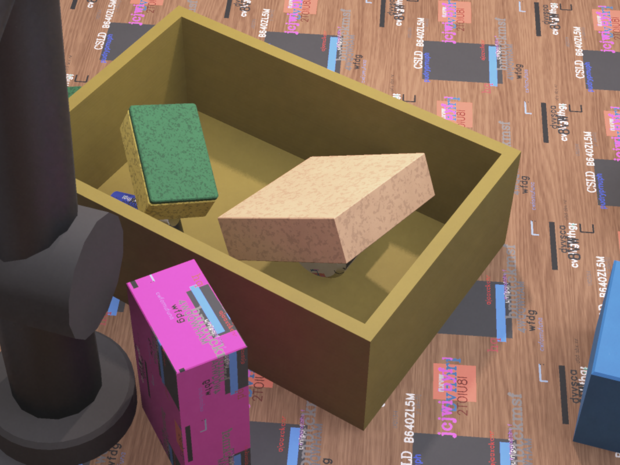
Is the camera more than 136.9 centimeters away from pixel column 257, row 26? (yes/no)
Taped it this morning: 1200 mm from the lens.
no
